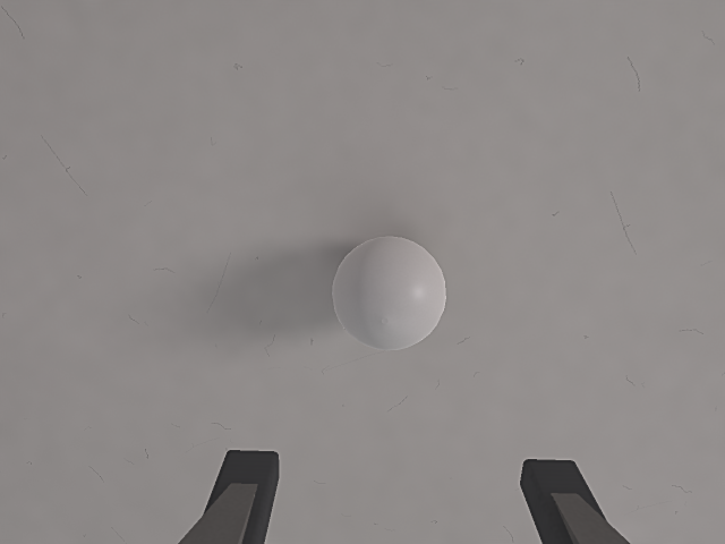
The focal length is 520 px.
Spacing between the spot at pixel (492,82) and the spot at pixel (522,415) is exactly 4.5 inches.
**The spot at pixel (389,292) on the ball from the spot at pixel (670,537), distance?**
6.4 inches

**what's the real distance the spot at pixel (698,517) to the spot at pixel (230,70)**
9 inches

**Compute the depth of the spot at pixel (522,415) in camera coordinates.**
7.3 inches

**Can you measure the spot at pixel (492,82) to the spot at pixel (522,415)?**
4.5 inches

